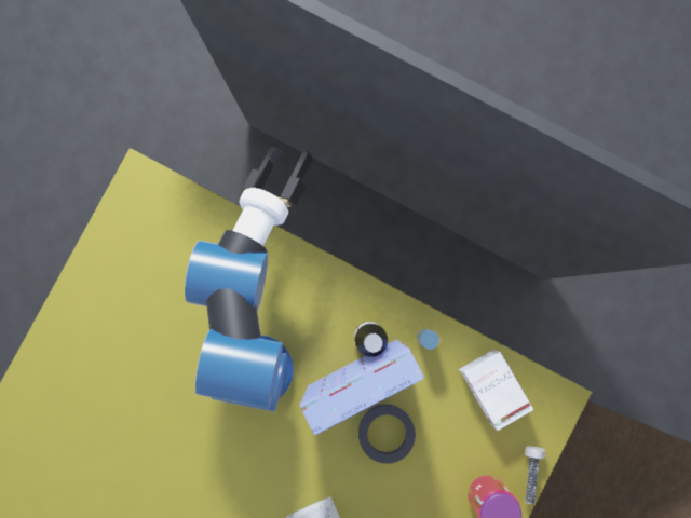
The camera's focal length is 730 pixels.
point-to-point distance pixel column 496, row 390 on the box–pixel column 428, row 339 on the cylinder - 163 mm.
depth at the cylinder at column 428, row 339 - 1372 mm.
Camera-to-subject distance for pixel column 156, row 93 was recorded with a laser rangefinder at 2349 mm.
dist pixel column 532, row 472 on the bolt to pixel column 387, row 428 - 291 mm.
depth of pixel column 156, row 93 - 2349 mm.
